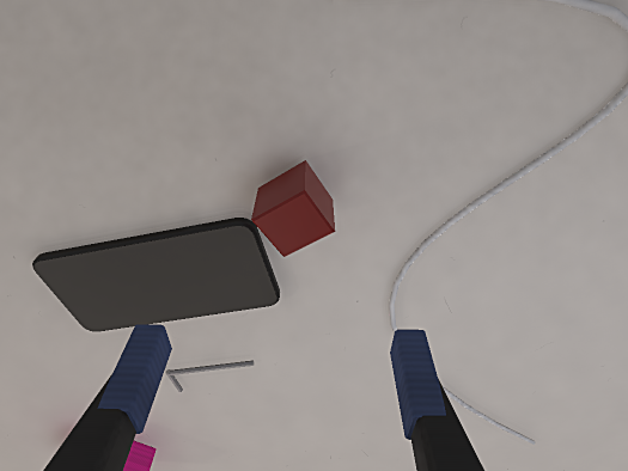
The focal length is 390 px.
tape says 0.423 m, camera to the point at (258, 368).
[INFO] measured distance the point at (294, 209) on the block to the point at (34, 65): 0.182 m
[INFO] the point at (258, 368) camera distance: 0.423 m
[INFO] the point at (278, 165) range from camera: 0.281 m
